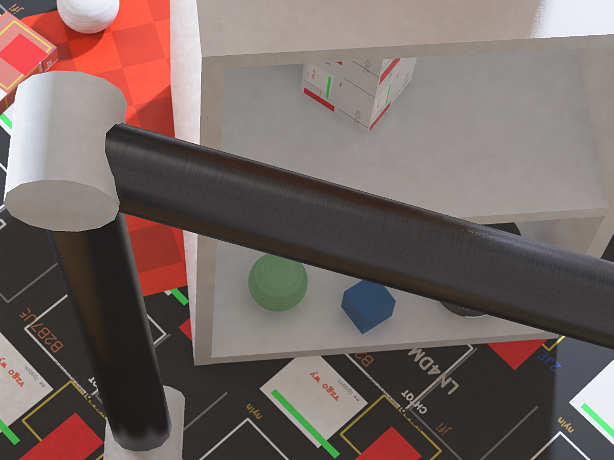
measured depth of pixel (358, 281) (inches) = 63.2
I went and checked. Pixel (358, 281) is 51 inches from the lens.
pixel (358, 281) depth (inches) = 51
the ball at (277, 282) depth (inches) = 48.9
